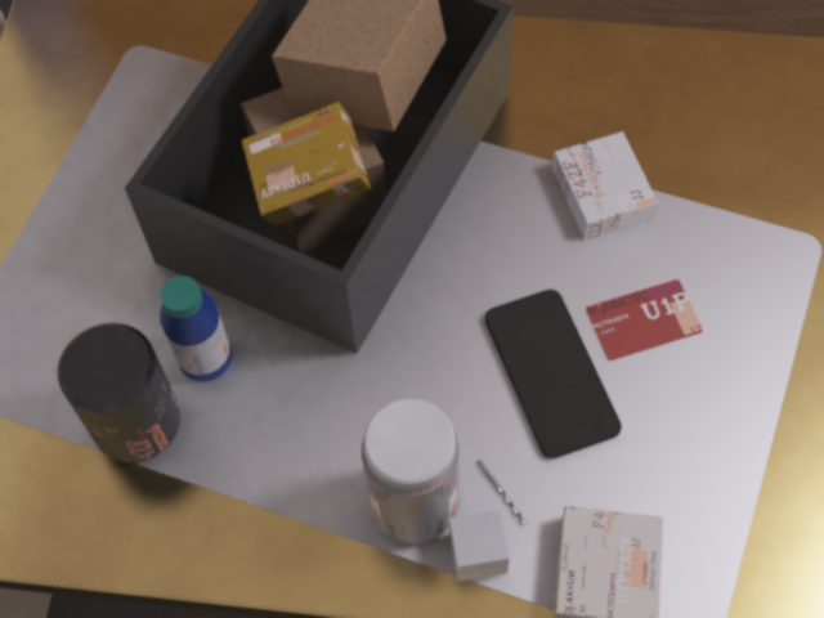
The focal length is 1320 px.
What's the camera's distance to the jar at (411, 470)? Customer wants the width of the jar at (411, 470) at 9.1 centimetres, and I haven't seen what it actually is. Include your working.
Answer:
True size ≈ 6.7 cm
Edge pixels: (363, 470), (458, 470)
Size in pixels = 458 - 363 = 95 px
Depth = focal length × true size / size in pixels = 1320 × 6.7 / 95 = 93.1 cm
